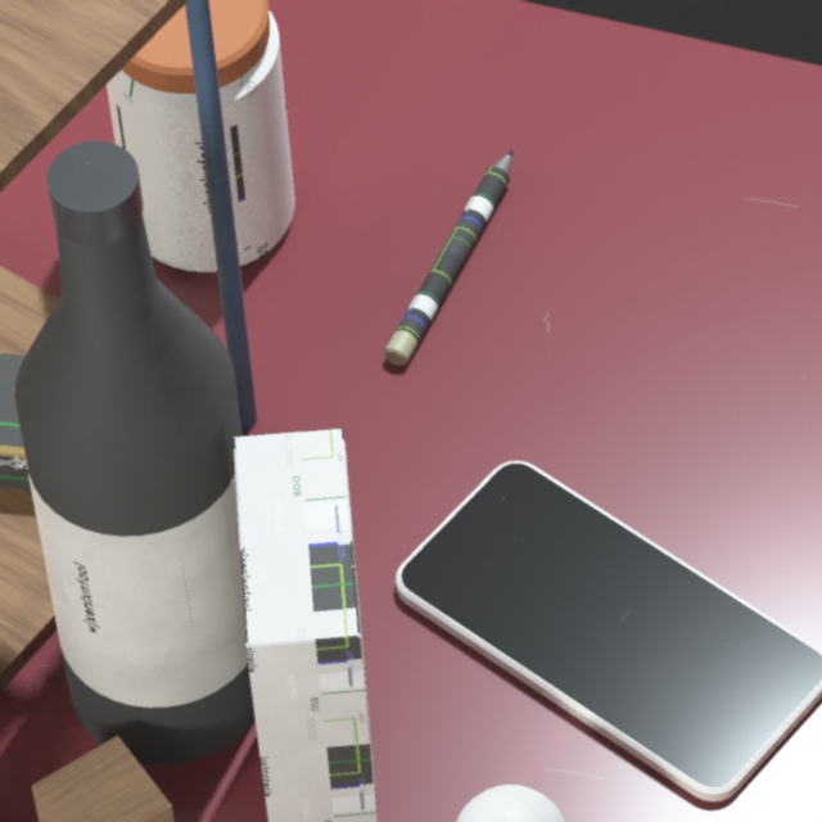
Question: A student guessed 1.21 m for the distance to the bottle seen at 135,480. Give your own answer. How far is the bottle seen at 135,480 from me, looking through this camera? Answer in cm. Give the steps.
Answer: Physical size ≈ 7.4 cm
Edges: (29, 471), (240, 432)
Size in pixels = √((240 - 29)² + (471 - 432)²) = 215 px
Focal length ≈ 4570 px
Distance from the camera = focal length · physical size / size in pixels = 4570 · 7.4 / 215 = 157.3 cm
